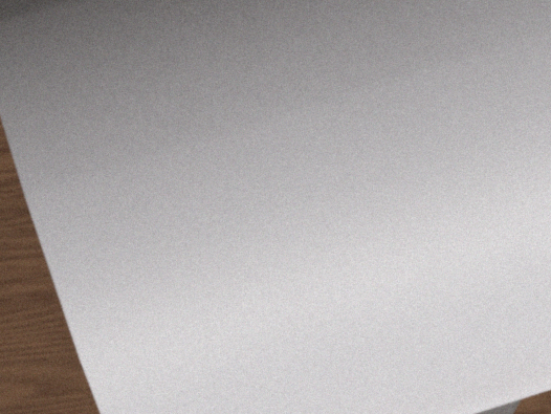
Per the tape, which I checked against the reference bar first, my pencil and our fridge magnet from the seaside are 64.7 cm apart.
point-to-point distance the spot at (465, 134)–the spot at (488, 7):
1.7 cm
